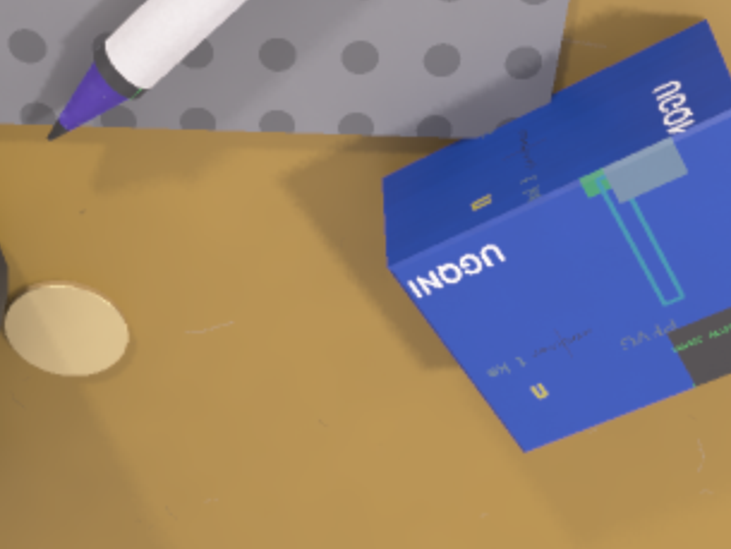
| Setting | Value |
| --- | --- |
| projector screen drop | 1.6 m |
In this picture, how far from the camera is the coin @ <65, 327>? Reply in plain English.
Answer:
The coin @ <65, 327> has a depth from the camera of 0.265 m.
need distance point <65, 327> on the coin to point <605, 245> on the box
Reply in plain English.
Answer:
Taking depth into account, point <65, 327> on the coin and point <605, 245> on the box are 0.115 m apart.
